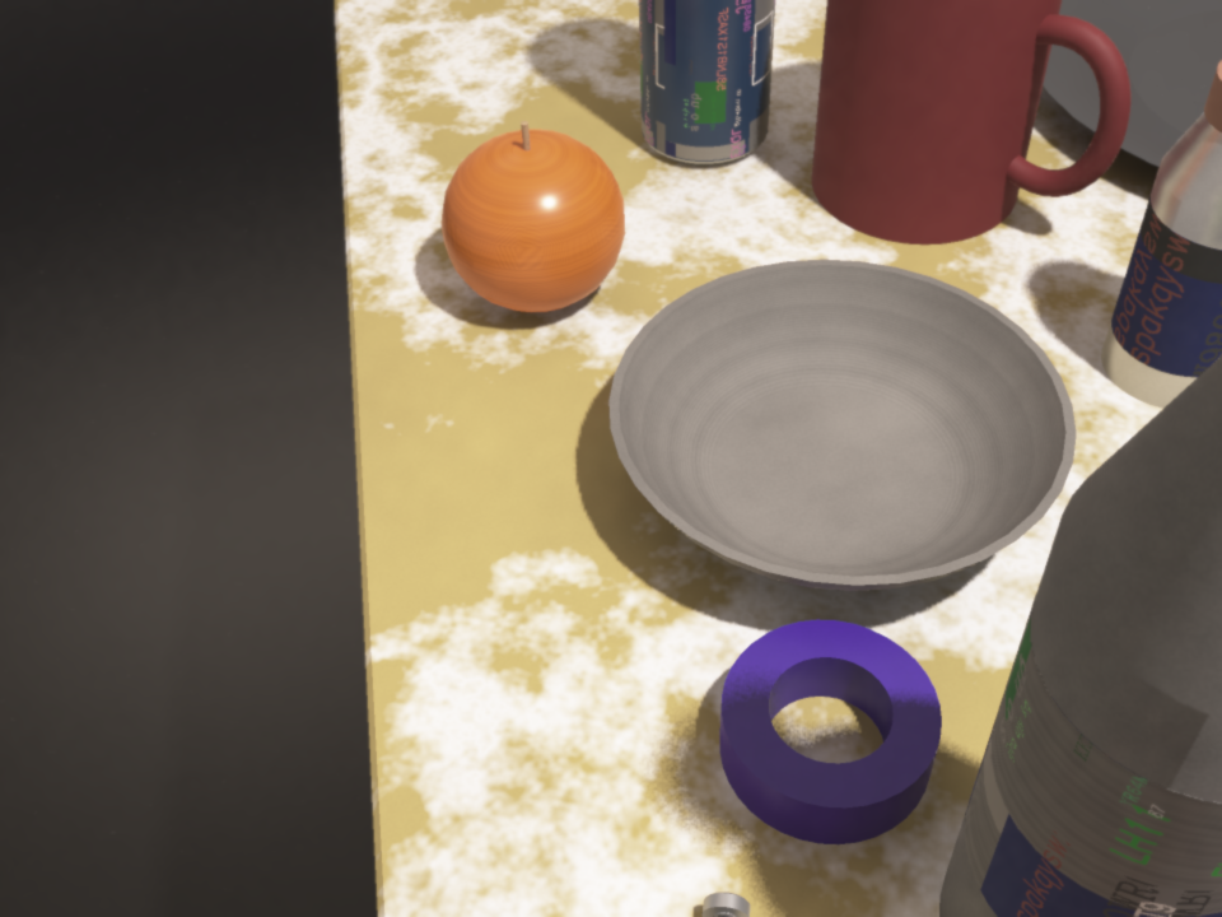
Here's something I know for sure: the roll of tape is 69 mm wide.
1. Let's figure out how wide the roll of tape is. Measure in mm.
69 mm
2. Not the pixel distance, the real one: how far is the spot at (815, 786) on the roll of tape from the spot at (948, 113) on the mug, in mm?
312 mm
